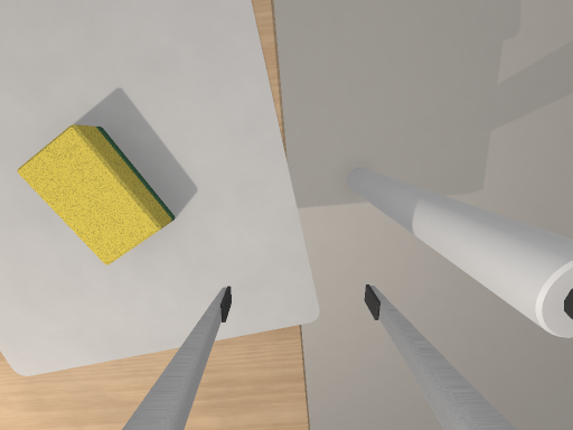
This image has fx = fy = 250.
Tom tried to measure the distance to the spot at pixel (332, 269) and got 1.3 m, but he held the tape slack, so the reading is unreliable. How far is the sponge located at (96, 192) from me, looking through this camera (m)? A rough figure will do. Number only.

0.19

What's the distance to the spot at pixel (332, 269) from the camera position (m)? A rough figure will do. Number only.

1.05

